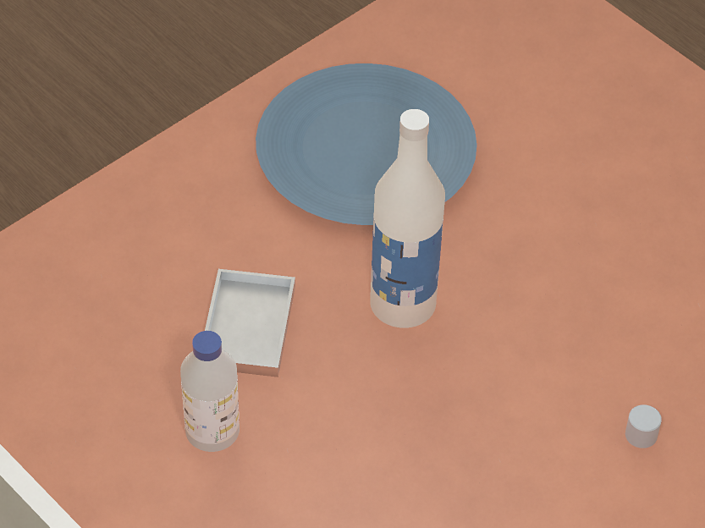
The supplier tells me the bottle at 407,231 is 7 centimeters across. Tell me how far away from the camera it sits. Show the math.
Physical size = 7.0 cm (as stated)
Edges: (373, 215), (443, 221)
Apparent size = sqrt((443 - 373)**2 + (221 - 215)**2) = 70 px
Focal length ~ 1980 px
Distance = focal length * physical size / apparent size = 1980 * 7.0 / 70 = 198.0 cm
